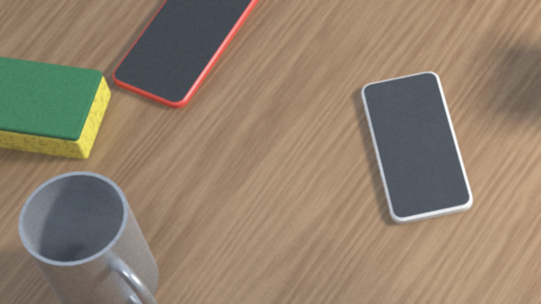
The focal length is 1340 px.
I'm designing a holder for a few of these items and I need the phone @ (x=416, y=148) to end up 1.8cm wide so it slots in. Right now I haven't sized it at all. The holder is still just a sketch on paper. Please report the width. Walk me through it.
Depth ≈ 114.6 cm
Edge pixels: (377, 156), (455, 137)
Size in the image = √((455 - 377)² + (156 - 137)²) = 80 px
Physical size = depth × size in the image / focal length = 114.6 × 80 / 1340 = 6.8 cm
